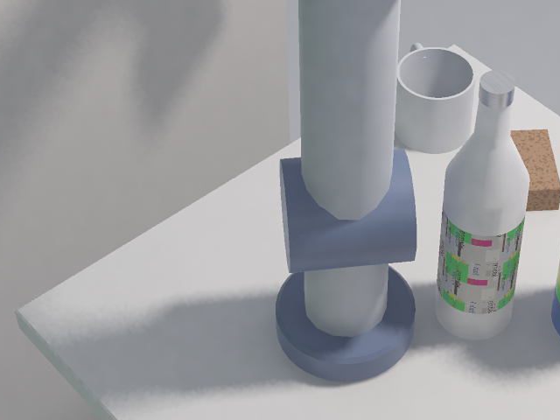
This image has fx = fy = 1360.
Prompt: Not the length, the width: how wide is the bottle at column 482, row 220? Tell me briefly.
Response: Approximately 0.074 meters.

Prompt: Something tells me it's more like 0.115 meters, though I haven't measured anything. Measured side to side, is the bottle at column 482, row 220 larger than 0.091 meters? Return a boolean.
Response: False

